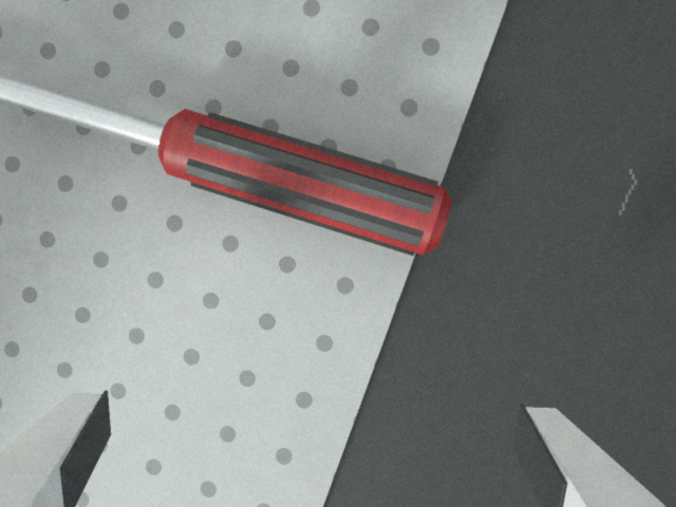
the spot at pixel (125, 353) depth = 0.195 metres
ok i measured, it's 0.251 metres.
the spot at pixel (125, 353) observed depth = 0.251 metres
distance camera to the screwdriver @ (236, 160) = 0.219 metres
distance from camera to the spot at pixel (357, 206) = 0.218 metres
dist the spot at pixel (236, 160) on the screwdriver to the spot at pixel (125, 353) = 0.091 metres
